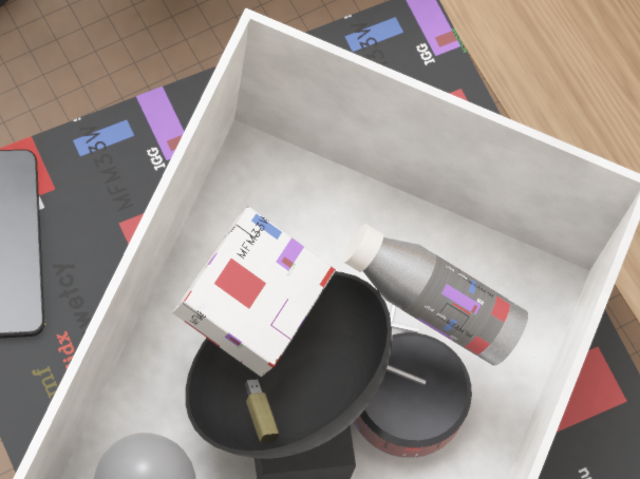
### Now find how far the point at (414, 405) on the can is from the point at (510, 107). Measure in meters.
1

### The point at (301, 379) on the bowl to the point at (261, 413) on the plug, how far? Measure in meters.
0.05

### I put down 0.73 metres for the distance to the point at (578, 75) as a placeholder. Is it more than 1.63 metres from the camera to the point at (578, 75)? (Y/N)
Y

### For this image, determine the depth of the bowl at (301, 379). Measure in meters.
1.48

